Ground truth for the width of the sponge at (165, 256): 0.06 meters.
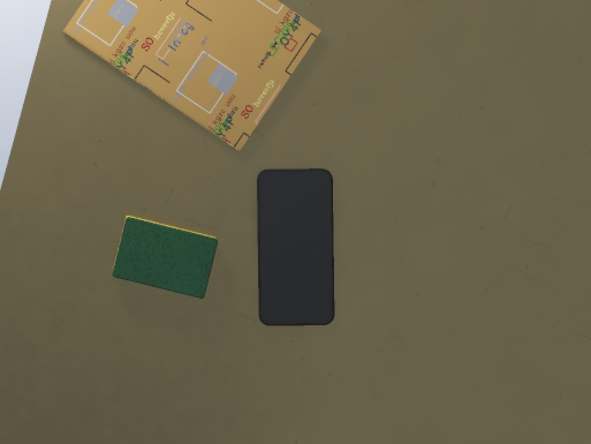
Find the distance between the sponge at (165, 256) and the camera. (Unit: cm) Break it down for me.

Real size ≈ 6.0 cm (your figure)
Edge pixels: (157, 286), (172, 226)
Size in the image = √((172 - 157)² + (286 - 226)²) = 62 px
Focal length ≈ 2330 px
Depth = focal length · real size / size in the image = 2330 · 6.0 / 62 = 225.5 cm
